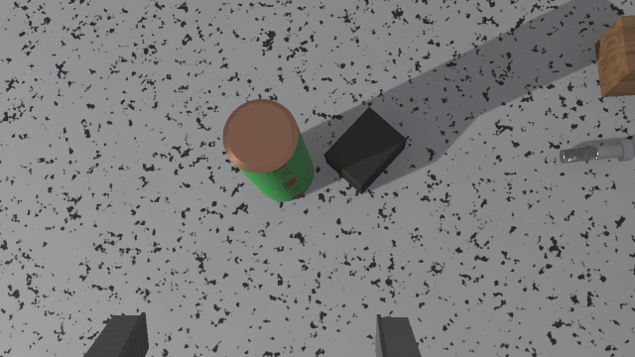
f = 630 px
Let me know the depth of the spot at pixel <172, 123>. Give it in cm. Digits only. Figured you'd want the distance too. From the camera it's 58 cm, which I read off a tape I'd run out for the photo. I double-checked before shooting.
58
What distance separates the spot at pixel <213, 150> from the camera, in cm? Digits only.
57.2
